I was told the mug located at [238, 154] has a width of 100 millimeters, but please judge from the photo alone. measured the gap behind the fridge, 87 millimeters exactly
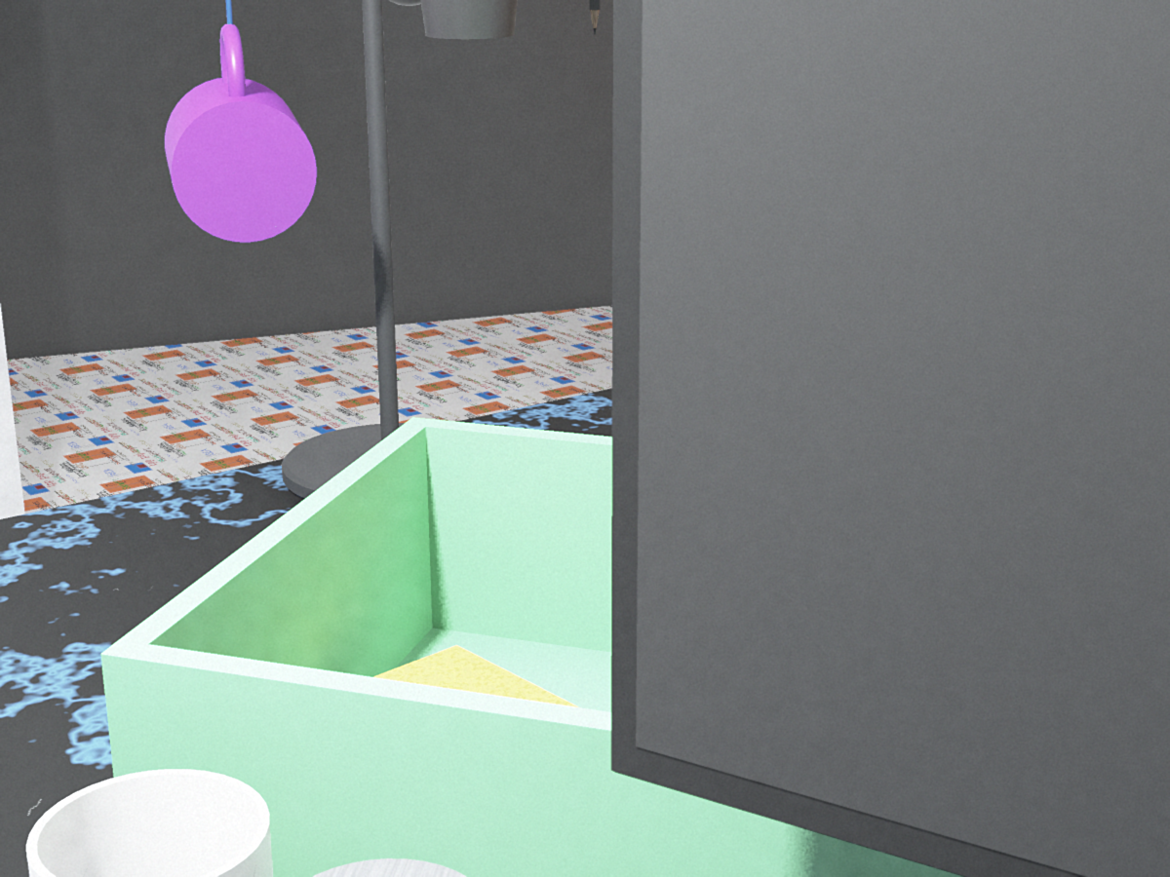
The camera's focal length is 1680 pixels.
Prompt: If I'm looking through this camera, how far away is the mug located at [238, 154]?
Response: 963 millimeters from the camera.

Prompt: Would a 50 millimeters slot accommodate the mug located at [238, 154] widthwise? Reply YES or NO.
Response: NO

